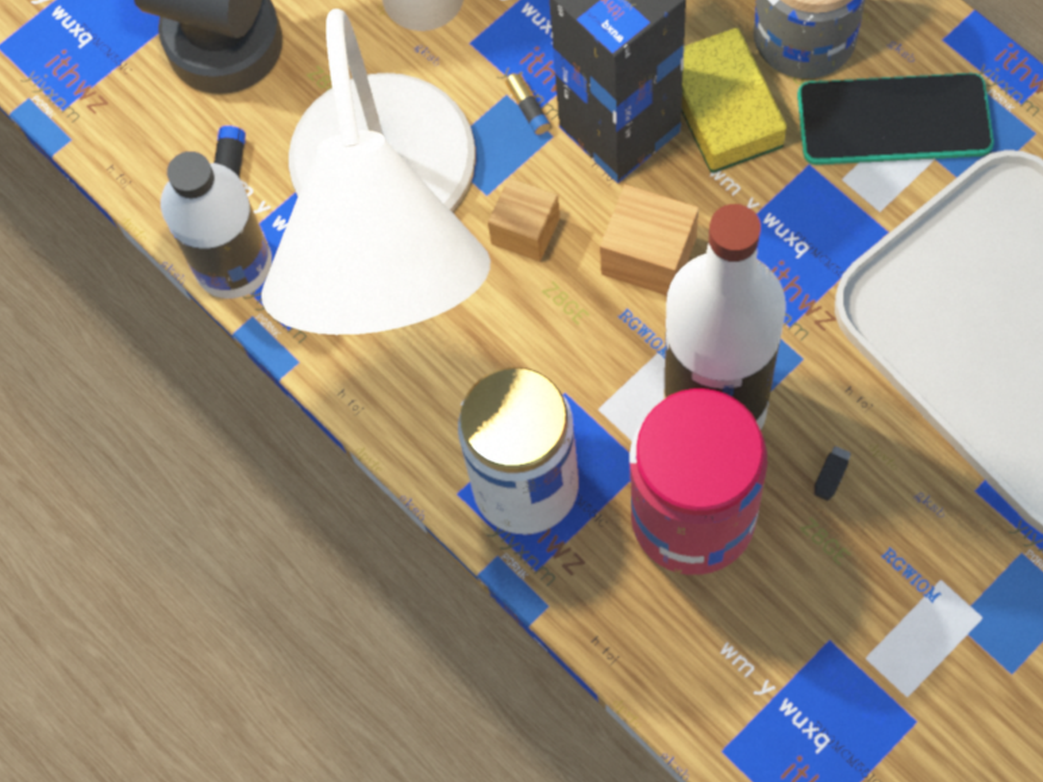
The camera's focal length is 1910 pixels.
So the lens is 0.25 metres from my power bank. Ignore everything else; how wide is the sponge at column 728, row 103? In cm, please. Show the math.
Depth ≈ 144.5 cm
Edge pixels: (685, 120), (764, 82)
Apparent size = √((764 − 685)² + (120 − 82)²) = 88 px
Actual size = depth × apparent size / focal length = 144.5 × 88 / 1910 = 6.7 cm
